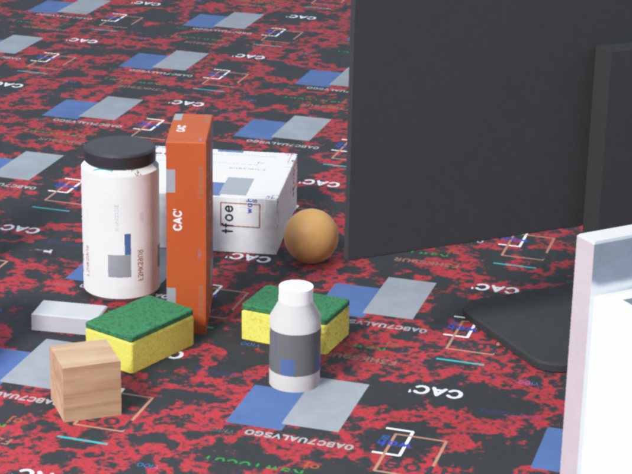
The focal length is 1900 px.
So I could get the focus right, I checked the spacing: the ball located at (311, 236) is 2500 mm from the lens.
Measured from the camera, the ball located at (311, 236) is 2500 mm away.
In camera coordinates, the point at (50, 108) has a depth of 3210 mm.
